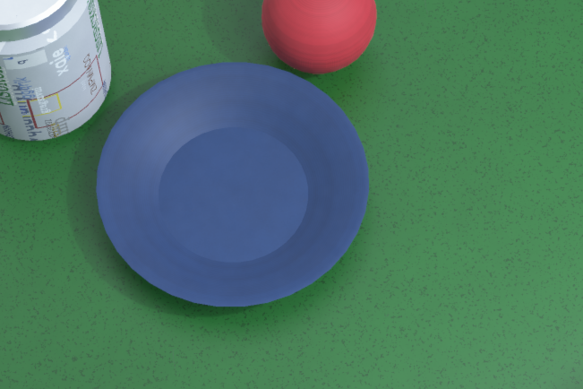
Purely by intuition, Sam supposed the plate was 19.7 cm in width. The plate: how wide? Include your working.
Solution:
Depth ≈ 80.1 cm
Endpoints: (97, 184), (368, 184)
Apparent size = 368 - 97 = 271 px
Focal length ≈ 1430 px
True size = depth * apparent size / focal length = 80.1 * 271 / 1430 = 15.2 cm
